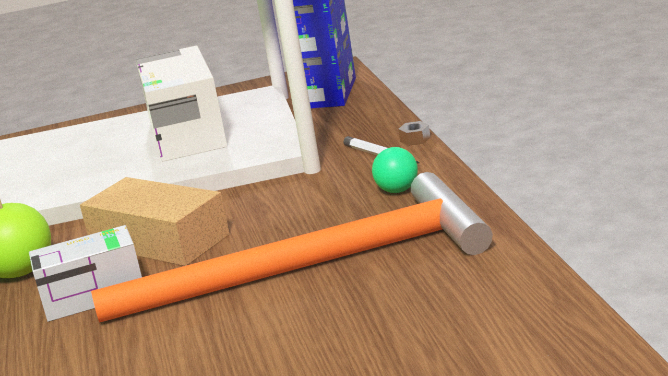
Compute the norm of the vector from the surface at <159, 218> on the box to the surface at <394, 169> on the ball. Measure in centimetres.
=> 20.3
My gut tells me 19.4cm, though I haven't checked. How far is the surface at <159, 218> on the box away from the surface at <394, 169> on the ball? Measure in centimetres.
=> 20.3
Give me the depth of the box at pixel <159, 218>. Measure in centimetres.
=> 90.1
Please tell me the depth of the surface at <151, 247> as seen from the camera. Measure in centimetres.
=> 92.2
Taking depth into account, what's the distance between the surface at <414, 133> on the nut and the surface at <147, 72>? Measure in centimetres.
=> 27
